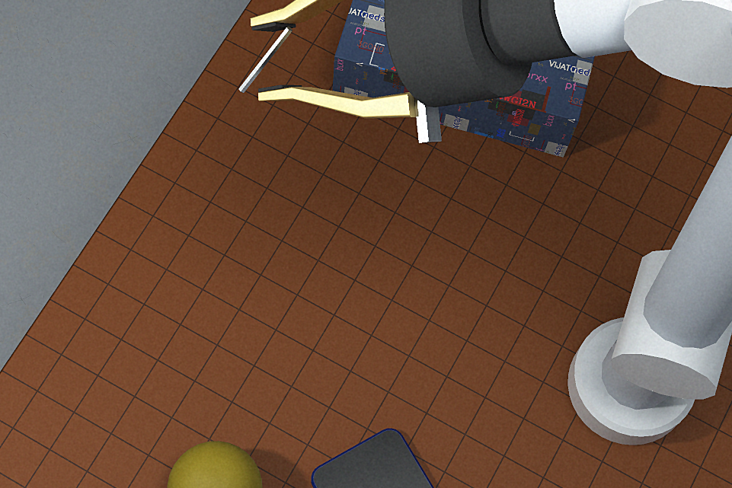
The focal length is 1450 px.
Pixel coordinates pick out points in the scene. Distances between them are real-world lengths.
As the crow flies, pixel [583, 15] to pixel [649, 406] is 44 centimetres.
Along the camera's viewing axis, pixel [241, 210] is 113 centimetres out.
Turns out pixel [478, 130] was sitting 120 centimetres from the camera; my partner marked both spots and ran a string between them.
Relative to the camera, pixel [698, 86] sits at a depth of 123 centimetres.
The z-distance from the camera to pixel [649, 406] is 109 centimetres.
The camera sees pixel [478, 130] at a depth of 120 centimetres.
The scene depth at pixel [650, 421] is 109 centimetres.
